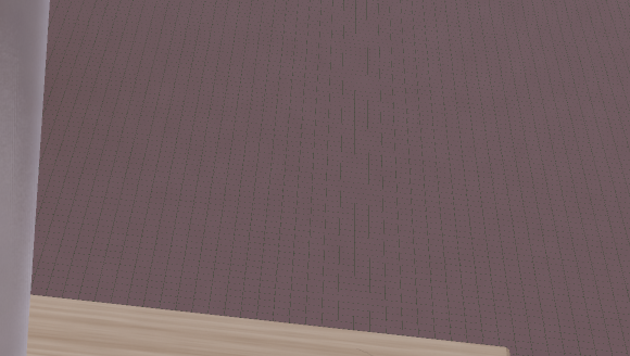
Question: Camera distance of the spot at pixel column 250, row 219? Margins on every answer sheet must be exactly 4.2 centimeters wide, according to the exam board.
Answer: About 354 centimeters from the camera.

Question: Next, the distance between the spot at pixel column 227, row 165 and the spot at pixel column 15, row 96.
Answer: About 327.3 centimeters.

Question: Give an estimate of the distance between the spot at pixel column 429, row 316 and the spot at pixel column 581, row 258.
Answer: About 34.7 centimeters apart.

